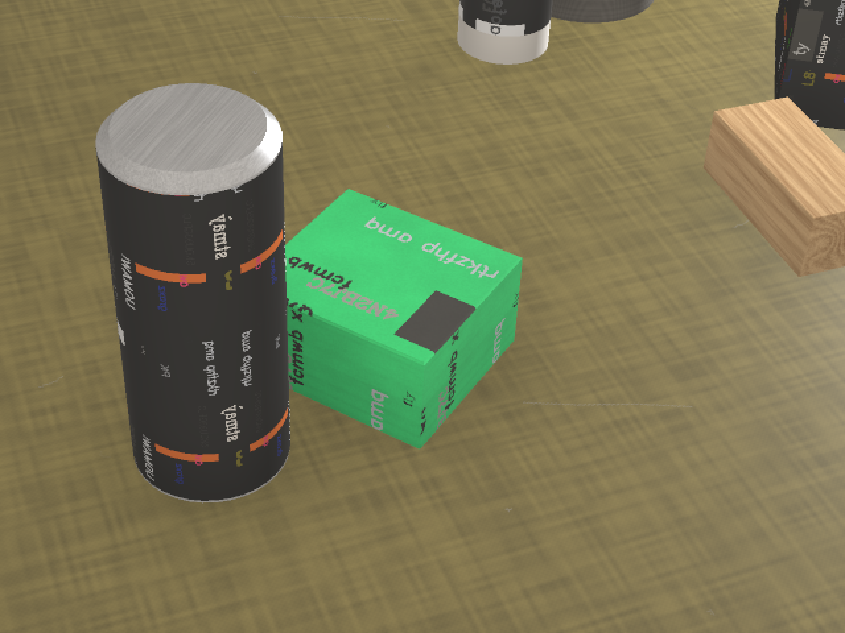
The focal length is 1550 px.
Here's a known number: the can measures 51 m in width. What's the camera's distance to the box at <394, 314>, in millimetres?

The depth is 524 millimetres.

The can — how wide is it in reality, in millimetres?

Roughly 51 millimetres. The 51 m figure must have the wrong number or unit.

